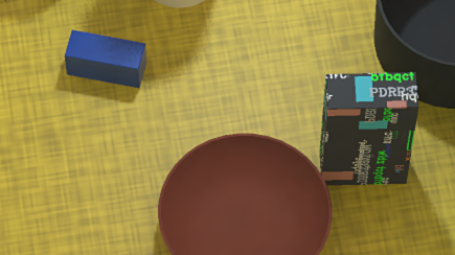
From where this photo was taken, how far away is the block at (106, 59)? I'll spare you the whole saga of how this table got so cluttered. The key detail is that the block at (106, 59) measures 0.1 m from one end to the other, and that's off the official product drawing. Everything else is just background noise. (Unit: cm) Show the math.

Physical size = 10.0 cm (given)
Edges: (66, 51), (144, 66)
Apparent size = sqrt((144 - 66)^2 + (66 - 51)^2) = 79 px
Focal length: about 2150 px
Distance = focal length * physical size / apparent size = 2150 * 10.0 / 79 = 272.2 cm
